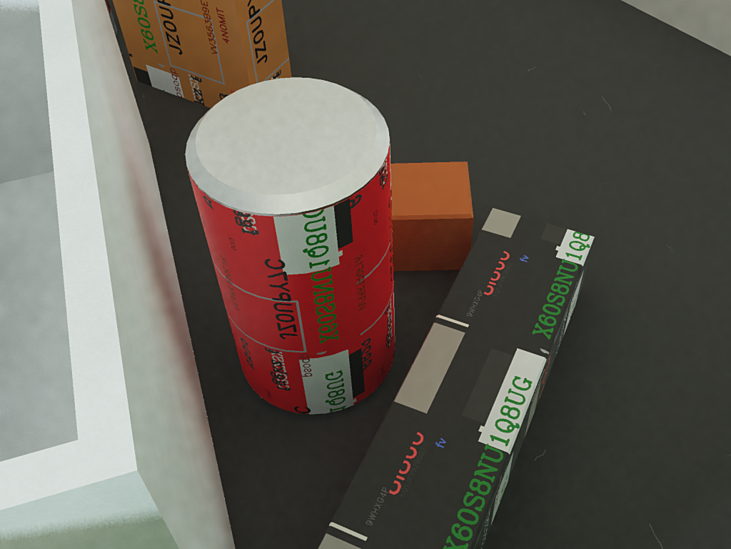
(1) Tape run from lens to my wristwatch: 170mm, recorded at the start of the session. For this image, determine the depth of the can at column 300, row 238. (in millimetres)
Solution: 252
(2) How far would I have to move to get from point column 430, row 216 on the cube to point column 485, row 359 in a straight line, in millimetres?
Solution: 77
